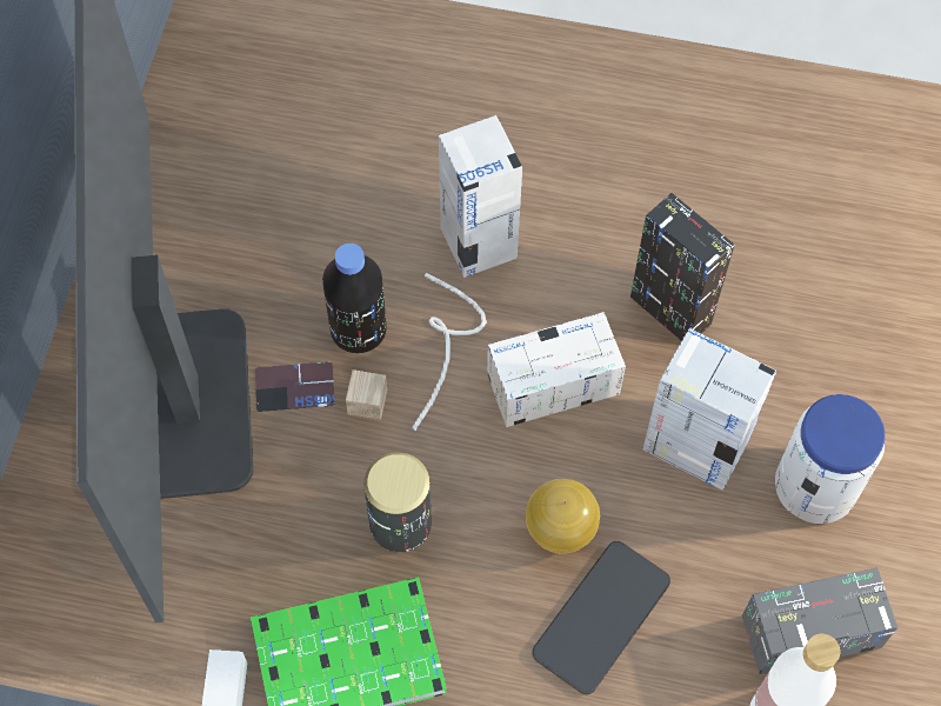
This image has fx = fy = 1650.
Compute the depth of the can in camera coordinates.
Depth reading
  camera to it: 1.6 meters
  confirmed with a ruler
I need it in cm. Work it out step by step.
Depth ≈ 160.0 cm (your figure)
There's nothing to calculate: the depth is 160.0 cm.
